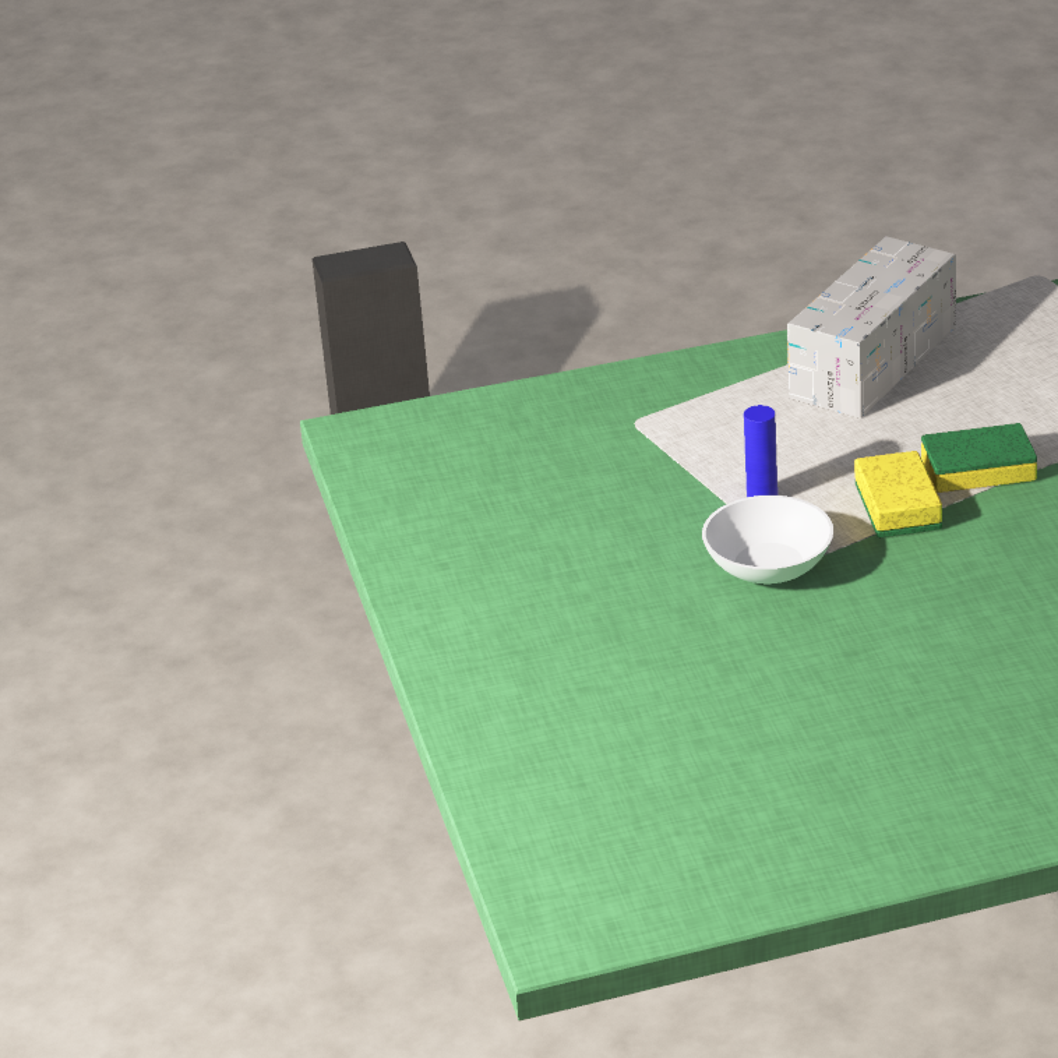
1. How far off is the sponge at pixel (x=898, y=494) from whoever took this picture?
About 2.73 m
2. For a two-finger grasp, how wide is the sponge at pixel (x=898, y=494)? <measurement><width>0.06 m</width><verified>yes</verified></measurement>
0.06 m
